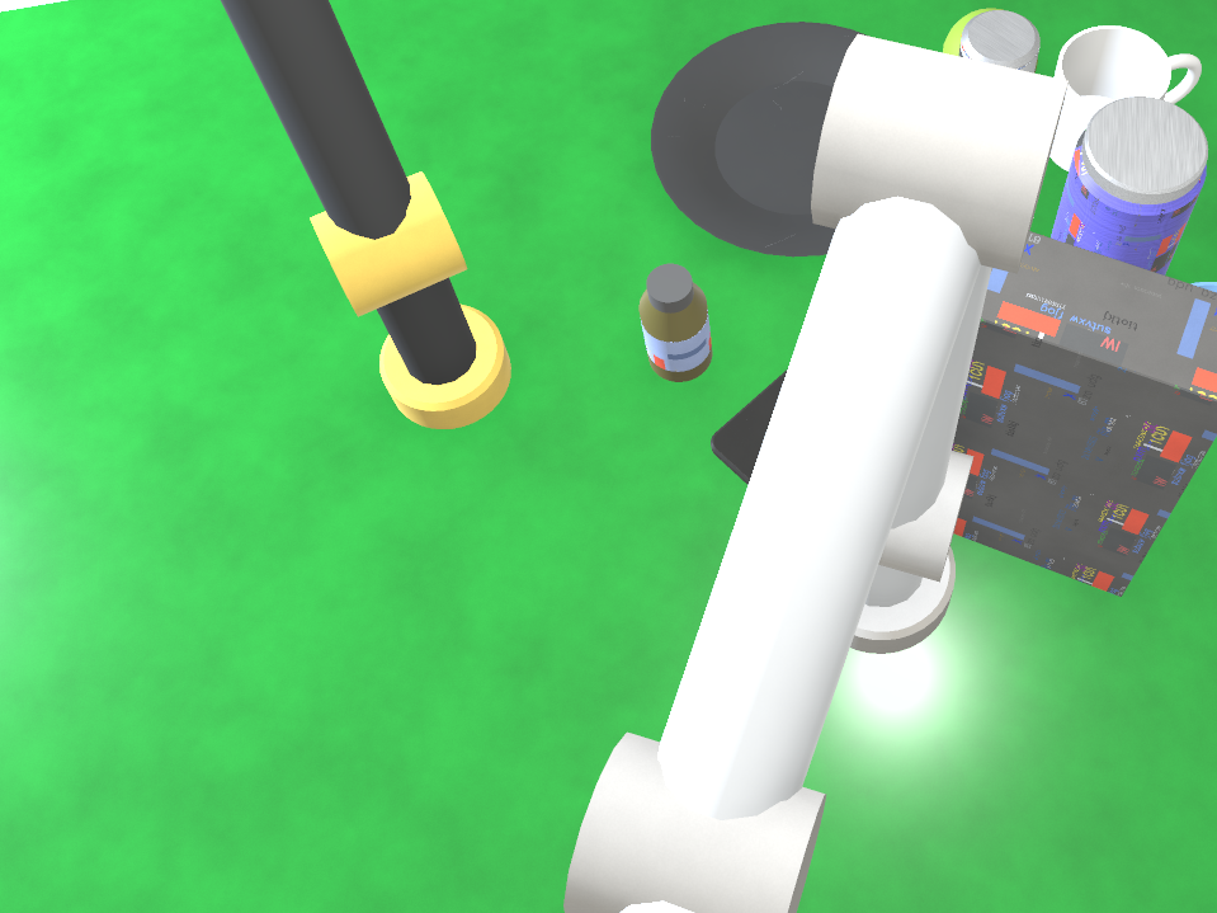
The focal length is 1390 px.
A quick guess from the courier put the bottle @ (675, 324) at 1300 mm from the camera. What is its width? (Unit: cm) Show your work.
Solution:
Depth ≈ 91.3 cm
Edge pixels: (642, 327), (708, 318)
Size in pixels = sqrt((708 - 642)^2 + (327 - 318)^2) = 67 px
Real size = depth * size in pixels / focal length = 91.3 * 67 / 1390 = 4.4 cm
